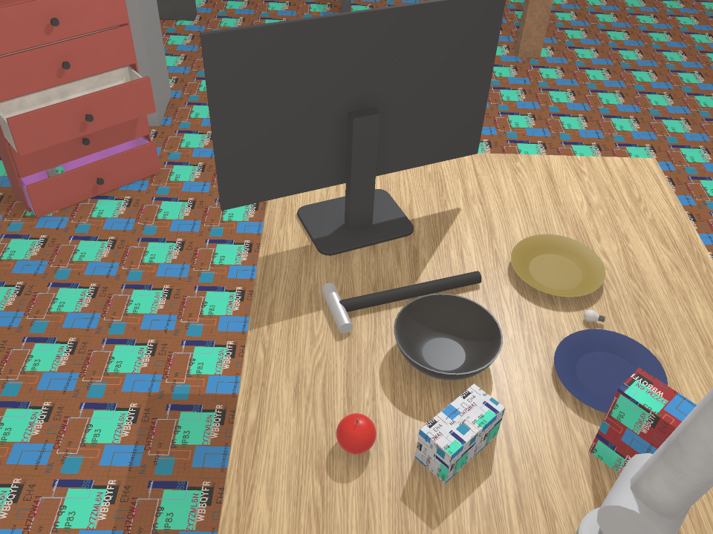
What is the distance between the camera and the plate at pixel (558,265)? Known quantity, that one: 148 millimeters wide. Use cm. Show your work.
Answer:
Real size = 14.8 cm (given)
Edge pixels: (513, 250), (603, 280)
Size in the image = √((603 − 513)² + (280 − 250)²) = 95 px
Focal length ≈ 700 px
Distance = focal length × real size ÷ size in the image = 700 × 14.8 ÷ 95 = 109.1 cm
